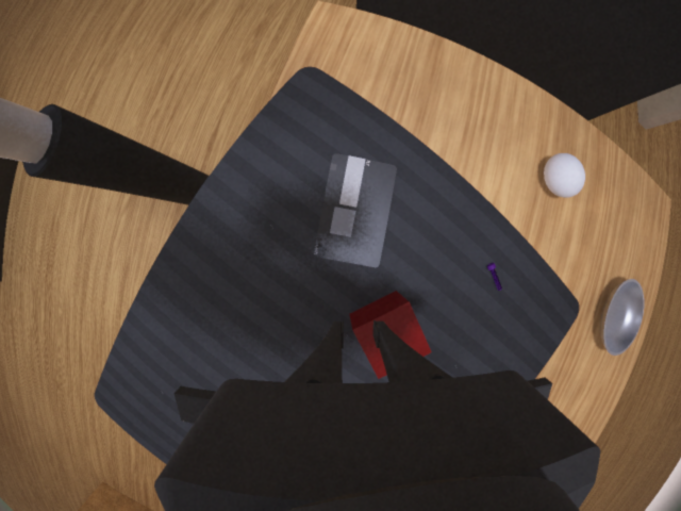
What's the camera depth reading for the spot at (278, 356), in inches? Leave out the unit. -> 9.7
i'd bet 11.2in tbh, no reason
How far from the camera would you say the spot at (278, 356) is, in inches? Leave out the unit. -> 9.7
